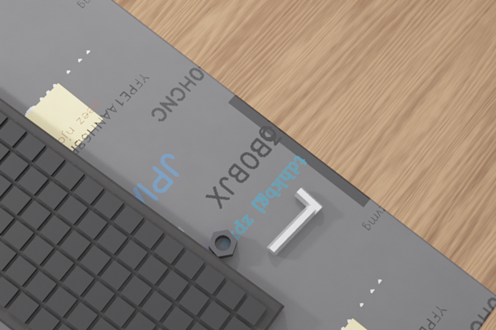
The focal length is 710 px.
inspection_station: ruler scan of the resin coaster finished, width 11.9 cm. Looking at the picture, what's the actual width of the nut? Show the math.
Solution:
Distance from the camera ~ 53.2 cm
Opposite edges: (211, 239), (235, 248)
Span in the image = sqrt((235 - 211)**2 + (248 - 239)**2) = 26 px
Actual span = distance from the camera * span in the image / focal length = 53.2 * 26 / 710 = 1.9 cm
